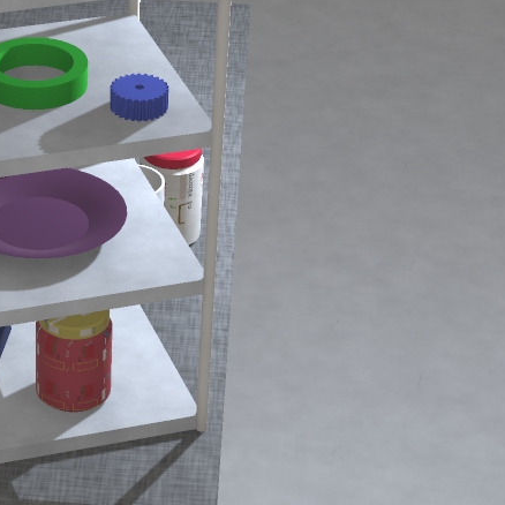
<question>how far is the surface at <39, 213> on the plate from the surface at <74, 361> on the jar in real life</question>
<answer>0.16 m.</answer>
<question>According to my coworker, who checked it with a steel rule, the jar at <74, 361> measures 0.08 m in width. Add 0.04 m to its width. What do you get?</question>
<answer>0.12 m.</answer>
